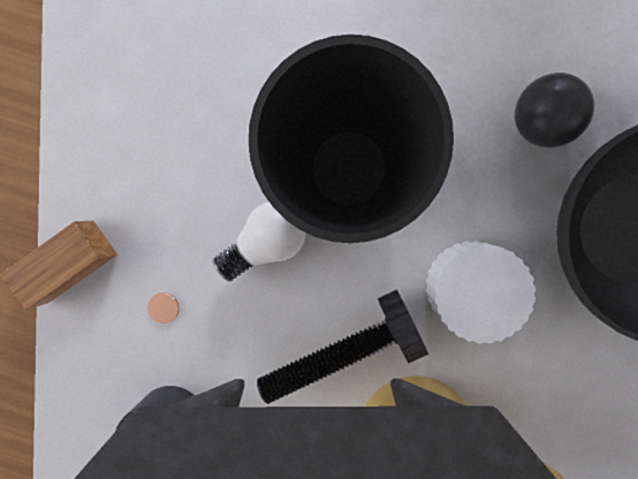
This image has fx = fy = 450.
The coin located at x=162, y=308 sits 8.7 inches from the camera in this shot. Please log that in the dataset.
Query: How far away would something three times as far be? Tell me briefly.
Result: That would be 26.1 inches.
